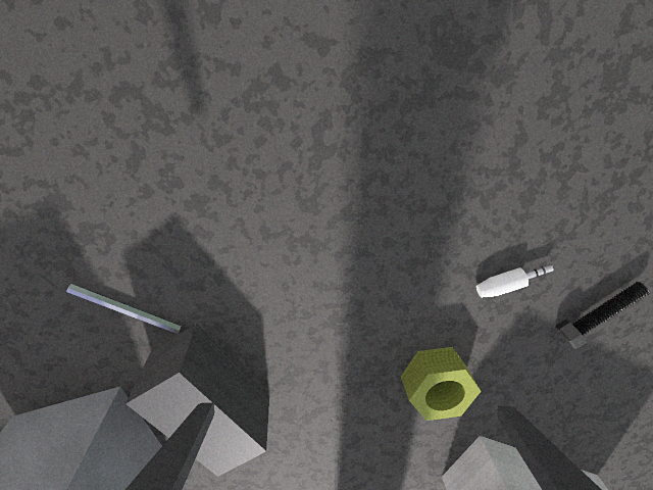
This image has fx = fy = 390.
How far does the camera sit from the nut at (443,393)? 8.2 inches
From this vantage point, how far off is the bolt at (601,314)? 7.6 inches
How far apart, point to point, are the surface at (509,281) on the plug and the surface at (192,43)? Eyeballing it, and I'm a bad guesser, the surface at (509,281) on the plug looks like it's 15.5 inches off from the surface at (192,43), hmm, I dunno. 6.5 inches
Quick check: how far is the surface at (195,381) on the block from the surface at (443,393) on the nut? 5.1 inches
